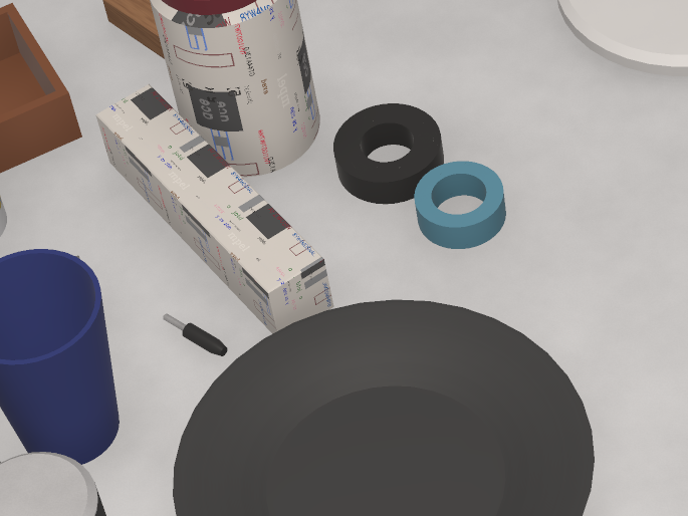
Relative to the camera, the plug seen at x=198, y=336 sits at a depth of 1.36 meters.
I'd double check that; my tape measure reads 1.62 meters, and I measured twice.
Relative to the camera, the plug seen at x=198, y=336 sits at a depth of 1.62 meters.
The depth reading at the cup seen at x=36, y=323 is 1.57 meters.
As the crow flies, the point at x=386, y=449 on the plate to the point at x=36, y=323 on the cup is 0.24 meters.
